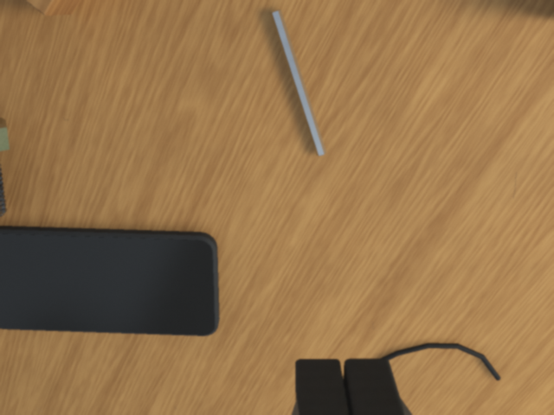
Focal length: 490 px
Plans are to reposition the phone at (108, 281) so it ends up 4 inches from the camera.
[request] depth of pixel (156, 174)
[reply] The camera is 10.3 inches from pixel (156, 174).
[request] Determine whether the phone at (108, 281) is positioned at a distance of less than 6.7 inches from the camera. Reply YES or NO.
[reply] NO
